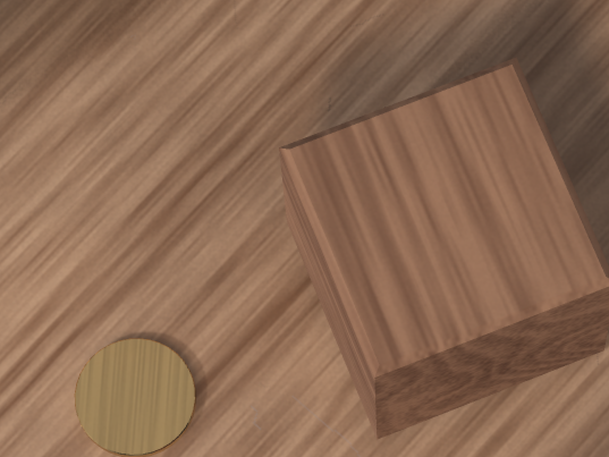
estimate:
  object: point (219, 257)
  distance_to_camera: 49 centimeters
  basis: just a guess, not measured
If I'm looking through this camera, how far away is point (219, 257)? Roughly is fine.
68 centimeters.
